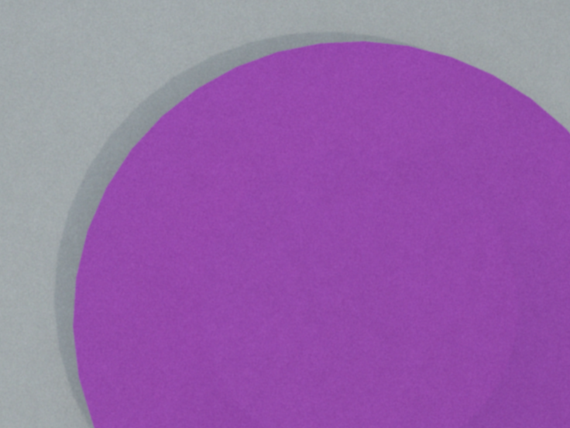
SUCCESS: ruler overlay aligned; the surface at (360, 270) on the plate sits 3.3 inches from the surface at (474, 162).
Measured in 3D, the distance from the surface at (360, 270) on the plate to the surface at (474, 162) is 3.3 inches.
